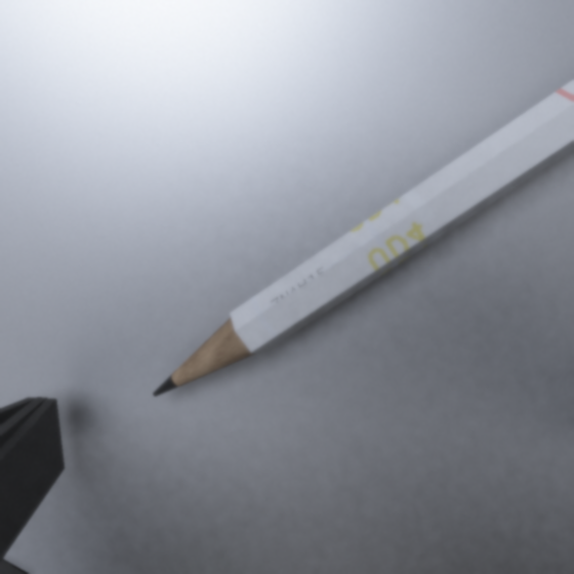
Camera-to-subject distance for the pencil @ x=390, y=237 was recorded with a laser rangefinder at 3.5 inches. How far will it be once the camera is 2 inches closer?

That comes to 1.5 inches.

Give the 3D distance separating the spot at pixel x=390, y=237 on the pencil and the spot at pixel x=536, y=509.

I get 2.7 inches.

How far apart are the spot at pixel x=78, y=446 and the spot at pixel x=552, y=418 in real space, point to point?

It comes to 3.7 inches.

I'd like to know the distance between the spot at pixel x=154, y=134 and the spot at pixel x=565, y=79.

Straight line: 2.8 inches.

